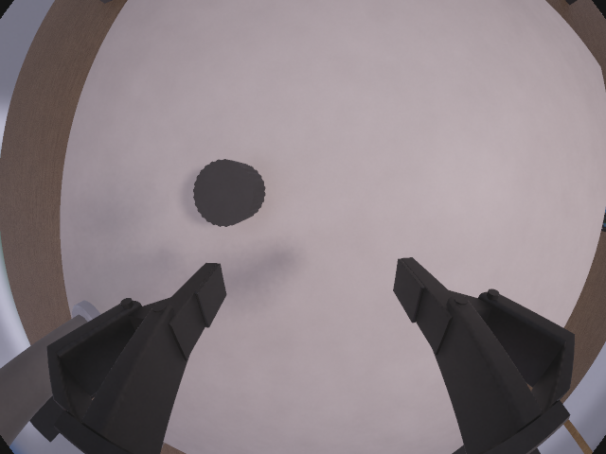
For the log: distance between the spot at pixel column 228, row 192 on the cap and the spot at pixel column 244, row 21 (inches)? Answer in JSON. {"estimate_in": 6.2}
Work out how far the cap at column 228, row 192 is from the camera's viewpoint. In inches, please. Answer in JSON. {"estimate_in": 5.3}
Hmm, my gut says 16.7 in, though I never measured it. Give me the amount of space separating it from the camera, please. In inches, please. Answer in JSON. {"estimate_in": 5.3}
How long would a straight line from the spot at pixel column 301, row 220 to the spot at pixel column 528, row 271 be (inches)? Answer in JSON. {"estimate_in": 9.5}
